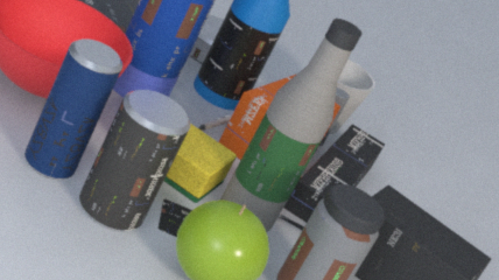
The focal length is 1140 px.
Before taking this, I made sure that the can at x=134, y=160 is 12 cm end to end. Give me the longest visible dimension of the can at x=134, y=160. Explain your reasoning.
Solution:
Physical size = 12.0 cm (given)
So the length is 12.0 cm.
